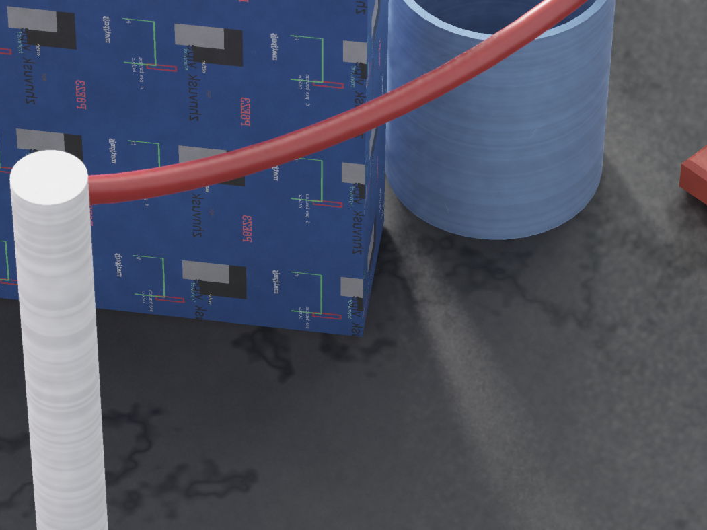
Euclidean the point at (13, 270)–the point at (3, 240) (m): 0.014
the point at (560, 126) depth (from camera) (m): 1.295
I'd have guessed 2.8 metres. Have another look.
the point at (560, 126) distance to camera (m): 1.295
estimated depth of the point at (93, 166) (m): 1.252
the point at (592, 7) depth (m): 1.271
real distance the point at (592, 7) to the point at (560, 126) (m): 0.046
